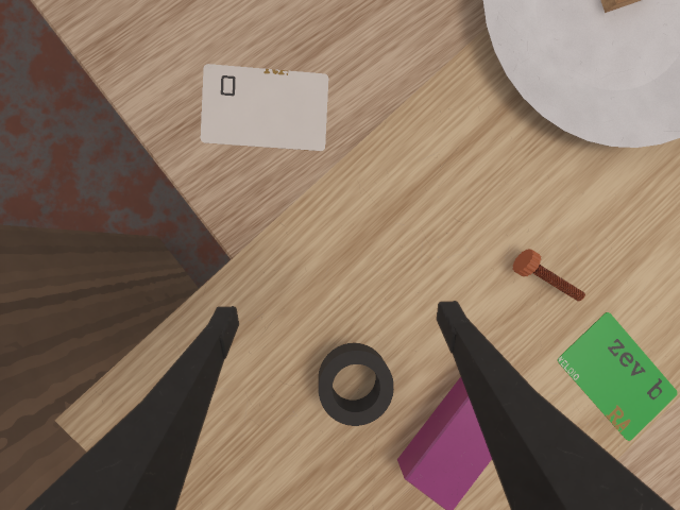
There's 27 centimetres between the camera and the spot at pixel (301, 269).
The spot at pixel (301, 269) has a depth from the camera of 27 centimetres.
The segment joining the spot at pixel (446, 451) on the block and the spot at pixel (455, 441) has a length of 0.9 centimetres.
